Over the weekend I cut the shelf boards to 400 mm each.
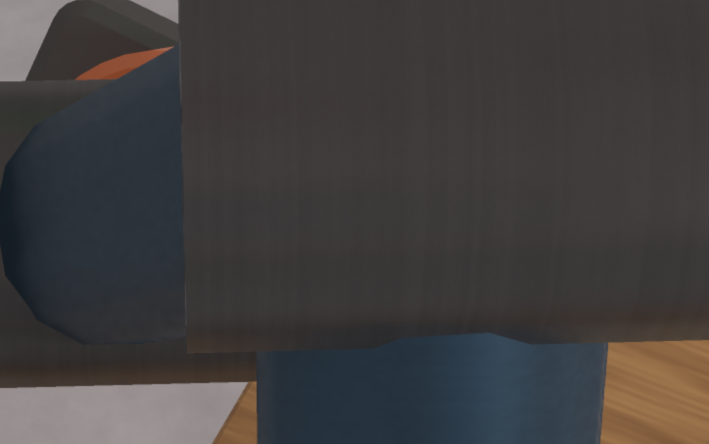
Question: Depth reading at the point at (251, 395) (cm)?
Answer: 79.6 cm.

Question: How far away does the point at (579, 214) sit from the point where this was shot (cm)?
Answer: 26.8 cm.

